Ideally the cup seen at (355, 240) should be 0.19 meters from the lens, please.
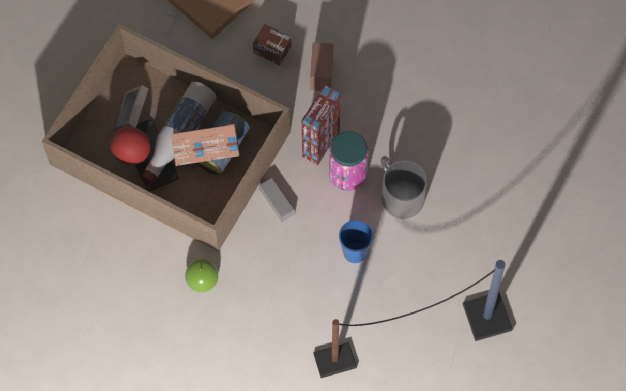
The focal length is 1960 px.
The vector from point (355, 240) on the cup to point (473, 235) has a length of 0.24 meters.
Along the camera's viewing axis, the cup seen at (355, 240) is 3.97 meters out.
